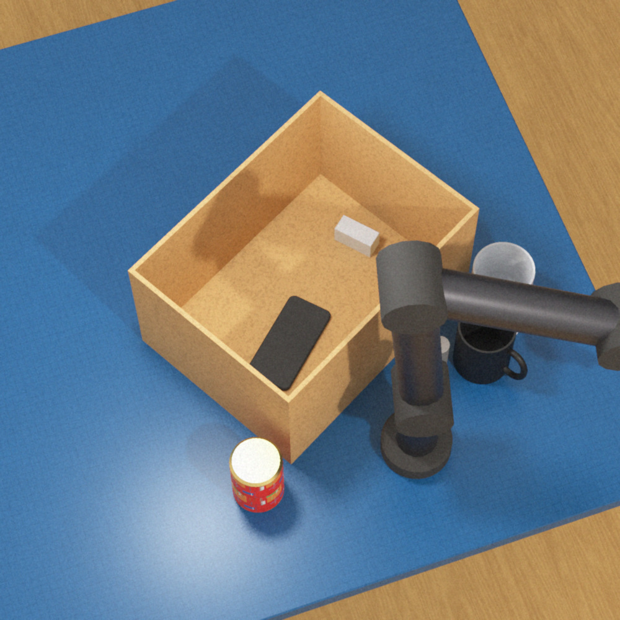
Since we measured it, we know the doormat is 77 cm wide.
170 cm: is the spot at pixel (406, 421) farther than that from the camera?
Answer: Yes.
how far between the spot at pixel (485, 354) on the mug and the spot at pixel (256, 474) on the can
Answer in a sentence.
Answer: The spot at pixel (485, 354) on the mug and the spot at pixel (256, 474) on the can are 37 cm apart.
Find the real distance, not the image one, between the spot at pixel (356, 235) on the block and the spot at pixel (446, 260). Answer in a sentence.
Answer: The segment joining the spot at pixel (356, 235) on the block and the spot at pixel (446, 260) has a length of 20 cm.
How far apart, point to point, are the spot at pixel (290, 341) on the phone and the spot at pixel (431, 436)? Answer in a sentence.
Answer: The 3D distance between the spot at pixel (290, 341) on the phone and the spot at pixel (431, 436) comes to 29 cm.
